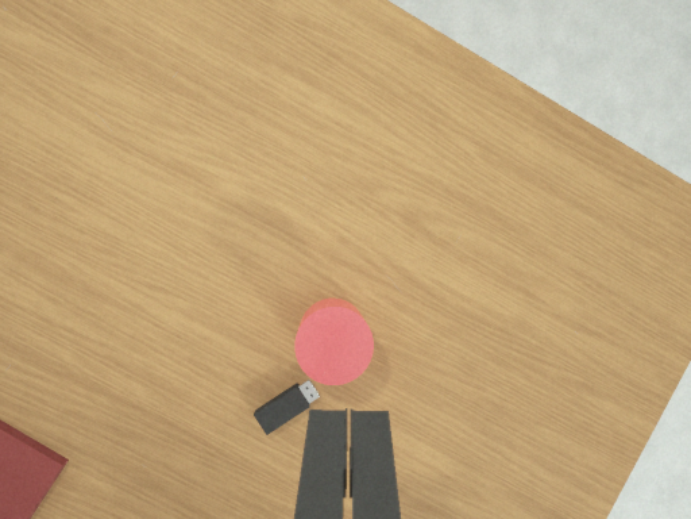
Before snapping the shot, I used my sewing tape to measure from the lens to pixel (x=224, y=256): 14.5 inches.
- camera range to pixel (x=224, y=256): 14.5 inches.
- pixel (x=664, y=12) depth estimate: 55.6 inches.
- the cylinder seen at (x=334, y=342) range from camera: 12.4 inches.
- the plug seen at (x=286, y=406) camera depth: 14.2 inches.
